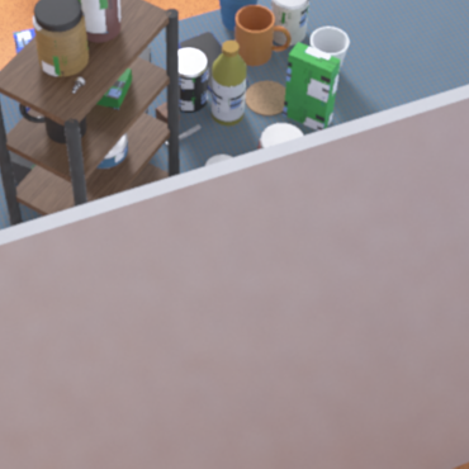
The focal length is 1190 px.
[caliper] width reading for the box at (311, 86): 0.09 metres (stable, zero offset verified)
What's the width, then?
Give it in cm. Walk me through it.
Physical size ≈ 9.0 cm, as given
Answer: 9.0 cm
